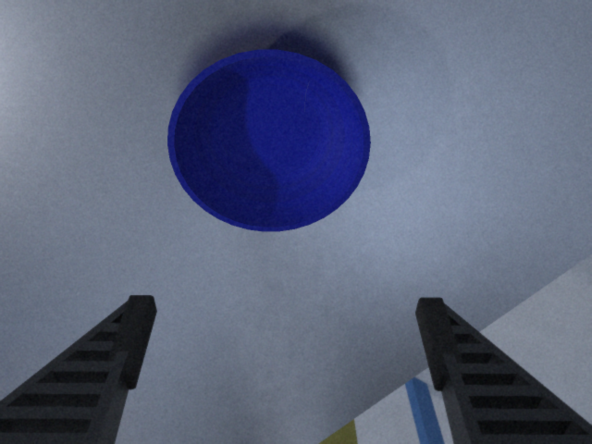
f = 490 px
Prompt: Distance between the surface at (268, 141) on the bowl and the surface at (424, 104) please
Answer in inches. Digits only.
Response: 3

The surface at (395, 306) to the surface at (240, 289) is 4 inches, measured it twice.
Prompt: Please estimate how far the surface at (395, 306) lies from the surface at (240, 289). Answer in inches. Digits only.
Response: 4

